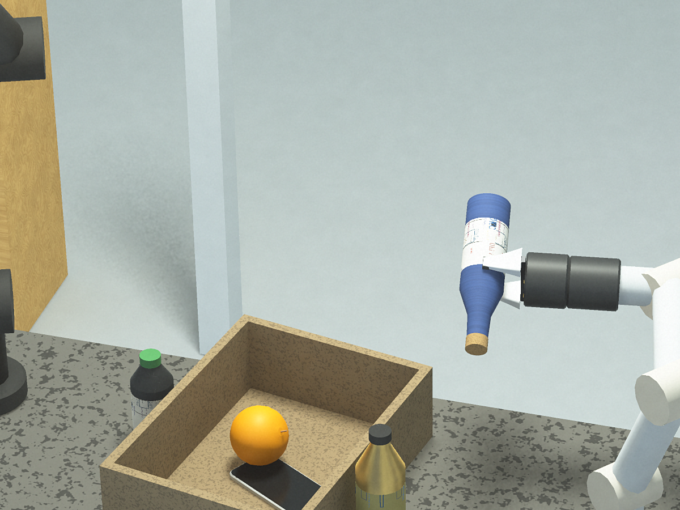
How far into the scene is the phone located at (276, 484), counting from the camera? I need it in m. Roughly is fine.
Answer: ~4 metres
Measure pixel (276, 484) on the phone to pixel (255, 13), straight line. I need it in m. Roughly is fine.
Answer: ~2.9 metres
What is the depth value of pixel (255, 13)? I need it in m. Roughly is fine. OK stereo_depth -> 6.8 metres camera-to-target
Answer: 6.8 metres
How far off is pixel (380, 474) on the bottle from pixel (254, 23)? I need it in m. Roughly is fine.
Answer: ~3.1 metres
